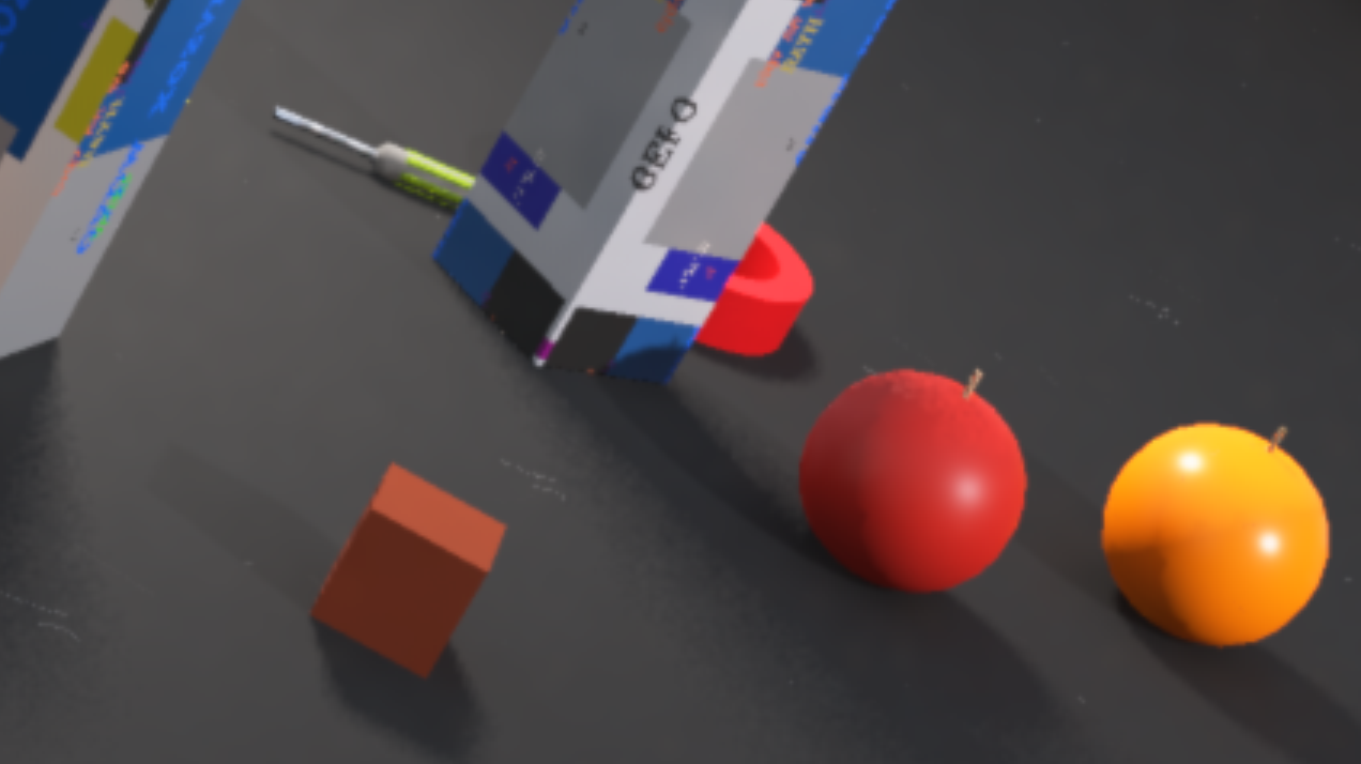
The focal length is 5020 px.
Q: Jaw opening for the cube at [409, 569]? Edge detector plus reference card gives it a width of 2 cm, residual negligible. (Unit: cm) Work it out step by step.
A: Physical size: about 2.0 cm (as stated)
So the width is 2.0 cm.
